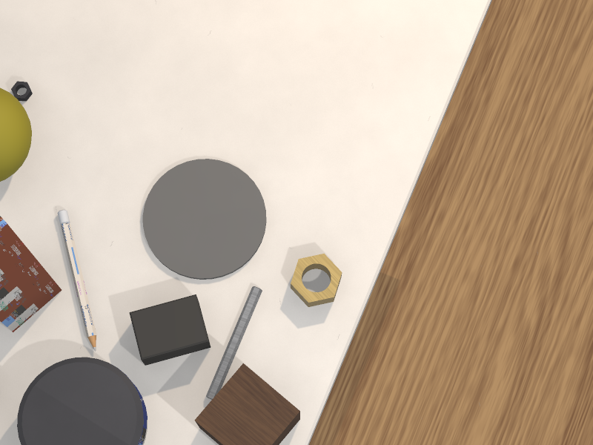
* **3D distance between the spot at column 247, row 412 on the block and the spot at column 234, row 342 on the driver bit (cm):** 7
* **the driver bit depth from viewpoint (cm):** 96
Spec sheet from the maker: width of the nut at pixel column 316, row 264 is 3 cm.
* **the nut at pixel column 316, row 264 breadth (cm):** 3
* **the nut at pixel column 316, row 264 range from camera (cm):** 90
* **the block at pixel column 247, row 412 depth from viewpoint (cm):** 84
